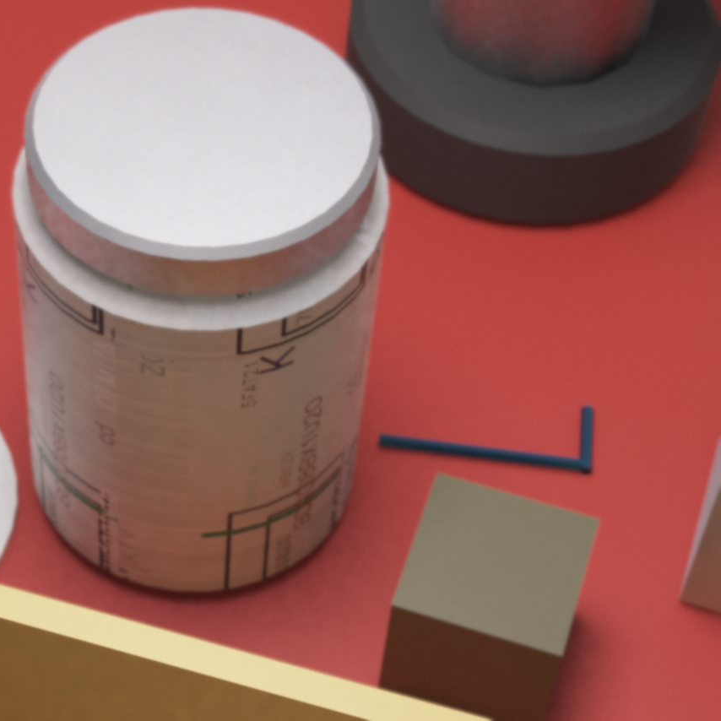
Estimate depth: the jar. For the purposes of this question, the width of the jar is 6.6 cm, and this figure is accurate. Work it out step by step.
Real size = 6.6 cm (as stated)
Endpoints: (18, 276), (372, 322)
Apparent size = √((372 − 18)² + (322 − 276)²) = 357 px
Focal length ≈ 2080 px
Distance = focal length × real size ÷ apparent size = 2080 × 6.6 ÷ 357 = 38.5 cm
